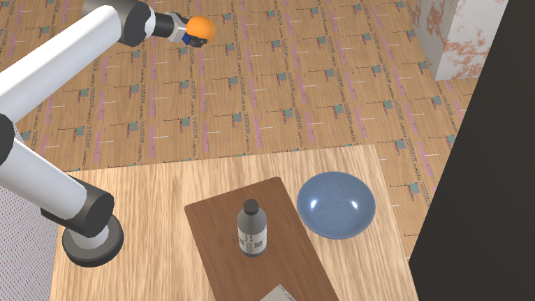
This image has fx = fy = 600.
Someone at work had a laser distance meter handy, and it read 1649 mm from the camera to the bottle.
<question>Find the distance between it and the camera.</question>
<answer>1649 mm.</answer>
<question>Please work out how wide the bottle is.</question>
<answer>78 mm.</answer>
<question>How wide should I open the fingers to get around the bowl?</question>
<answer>237 mm.</answer>
